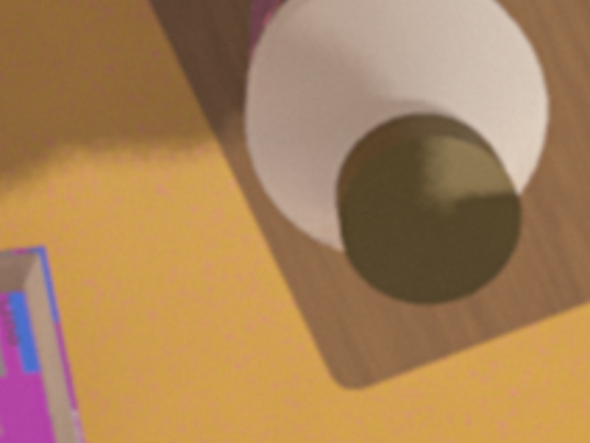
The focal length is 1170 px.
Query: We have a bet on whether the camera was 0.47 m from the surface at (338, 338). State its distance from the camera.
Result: roughly 0.407 m
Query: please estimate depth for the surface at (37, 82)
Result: roughly 0.37 m
